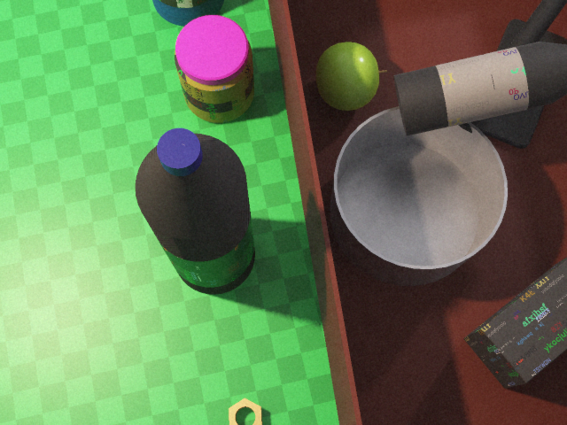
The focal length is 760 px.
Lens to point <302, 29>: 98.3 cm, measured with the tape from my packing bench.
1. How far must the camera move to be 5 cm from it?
93.3 cm
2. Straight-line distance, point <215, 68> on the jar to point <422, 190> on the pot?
Approximately 28.7 cm
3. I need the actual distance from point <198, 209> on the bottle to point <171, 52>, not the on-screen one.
Approximately 41.9 cm
